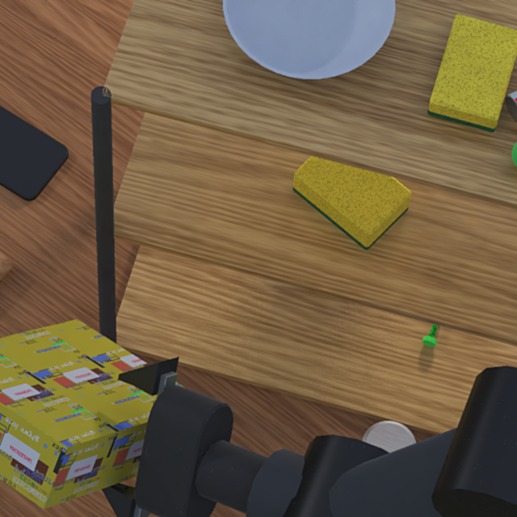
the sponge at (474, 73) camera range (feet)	6.7
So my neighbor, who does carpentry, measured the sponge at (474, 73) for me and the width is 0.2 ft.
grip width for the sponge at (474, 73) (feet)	0.2
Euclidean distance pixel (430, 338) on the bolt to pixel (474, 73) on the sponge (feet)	1.9
